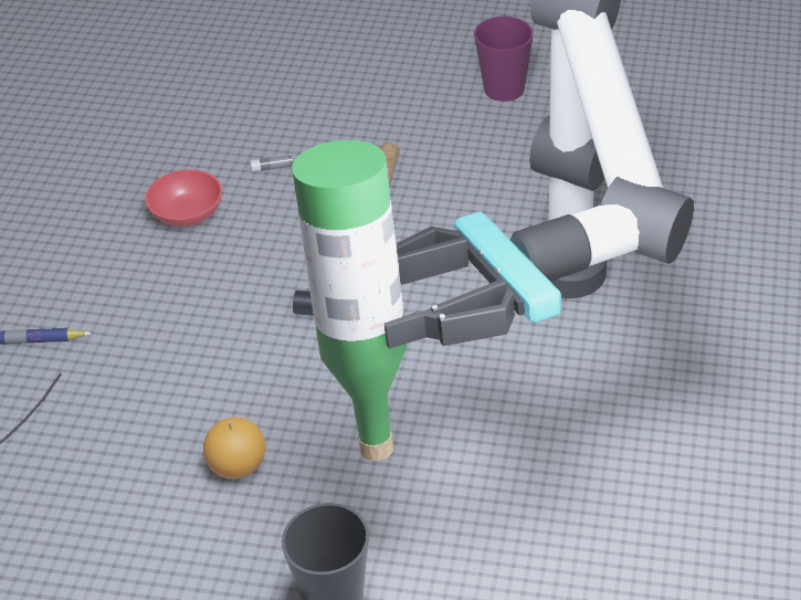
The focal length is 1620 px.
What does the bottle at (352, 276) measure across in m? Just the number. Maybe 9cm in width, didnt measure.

0.07

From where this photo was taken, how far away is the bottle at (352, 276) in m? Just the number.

1.33

